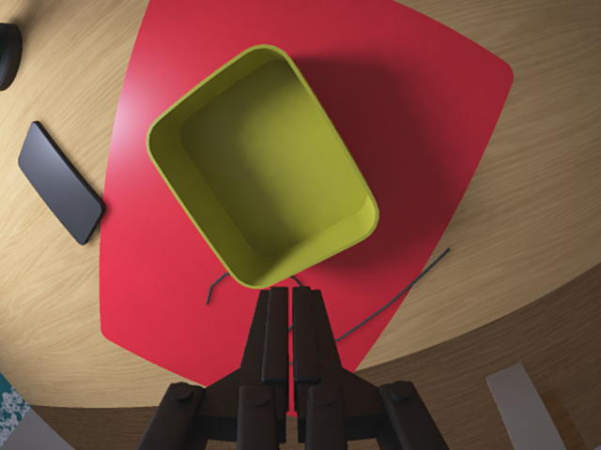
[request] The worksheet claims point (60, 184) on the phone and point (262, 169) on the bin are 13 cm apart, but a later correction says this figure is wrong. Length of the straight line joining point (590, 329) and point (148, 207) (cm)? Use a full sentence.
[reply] A string stretched from point (590, 329) to point (148, 207) would measure 223cm.
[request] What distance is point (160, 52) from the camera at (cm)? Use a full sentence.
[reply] The z-distance from the camera to point (160, 52) is 22.4cm.
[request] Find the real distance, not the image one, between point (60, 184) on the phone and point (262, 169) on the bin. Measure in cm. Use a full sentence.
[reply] The straight-line distance between point (60, 184) on the phone and point (262, 169) on the bin is 23.2cm.
